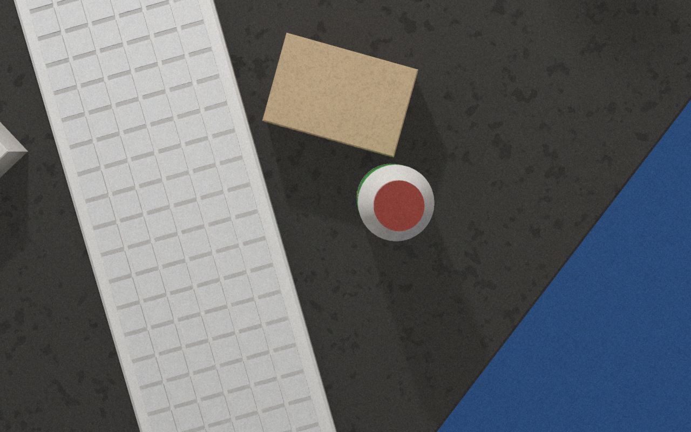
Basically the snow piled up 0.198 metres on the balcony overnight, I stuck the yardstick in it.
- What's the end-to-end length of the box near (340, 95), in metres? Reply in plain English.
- That's around 0.089 metres.
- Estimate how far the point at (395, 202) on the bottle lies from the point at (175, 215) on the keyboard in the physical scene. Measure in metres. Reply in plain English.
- About 0.186 metres, straight-line.
